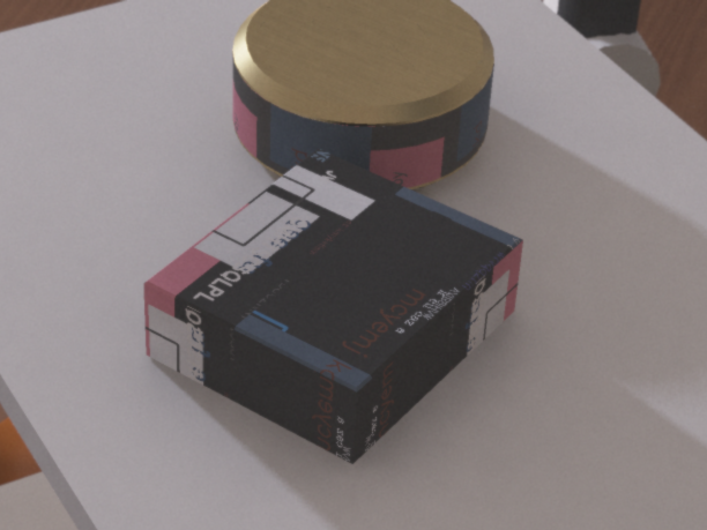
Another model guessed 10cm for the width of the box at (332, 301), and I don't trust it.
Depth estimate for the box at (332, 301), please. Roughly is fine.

55cm

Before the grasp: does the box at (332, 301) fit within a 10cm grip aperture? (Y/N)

Y

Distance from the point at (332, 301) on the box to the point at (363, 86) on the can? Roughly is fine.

10cm

